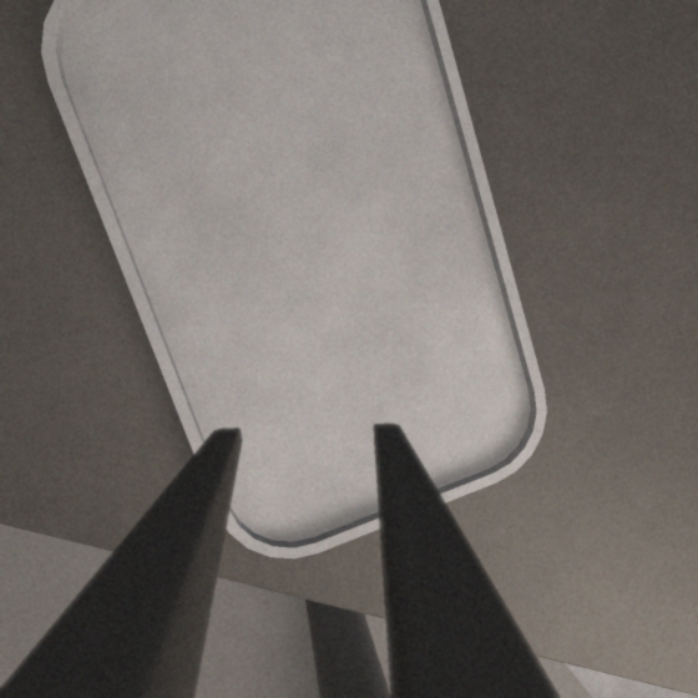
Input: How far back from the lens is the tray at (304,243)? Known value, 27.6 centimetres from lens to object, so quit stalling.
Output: 27.6 centimetres
